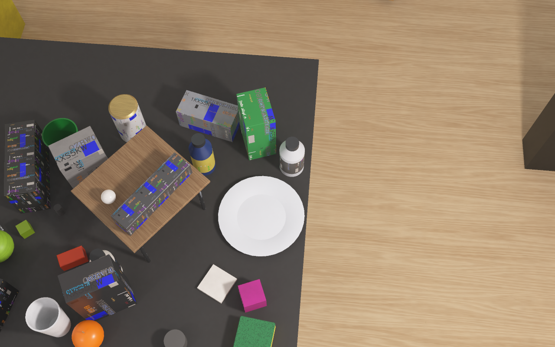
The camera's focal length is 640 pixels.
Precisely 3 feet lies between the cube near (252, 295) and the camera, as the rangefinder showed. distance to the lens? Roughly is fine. 3 feet
